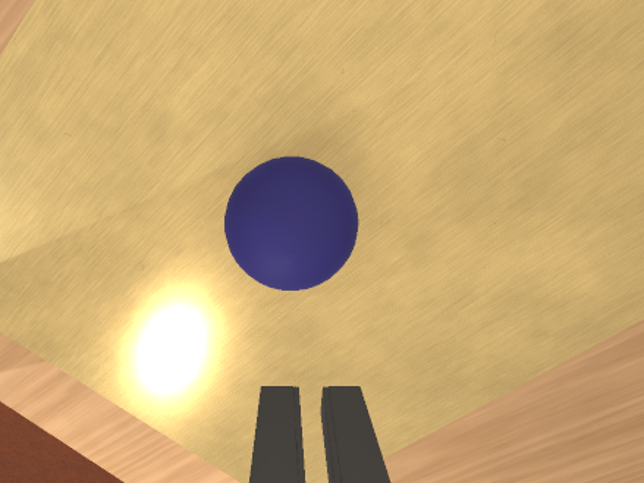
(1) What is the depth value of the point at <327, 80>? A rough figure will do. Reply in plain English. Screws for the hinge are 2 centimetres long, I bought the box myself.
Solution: The scene depth at the point at <327, 80> is 22 centimetres.
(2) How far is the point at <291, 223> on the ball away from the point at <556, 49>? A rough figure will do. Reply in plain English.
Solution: In the real scene, the point at <291, 223> on the ball and the point at <556, 49> are separated by 15 centimetres, point to point.
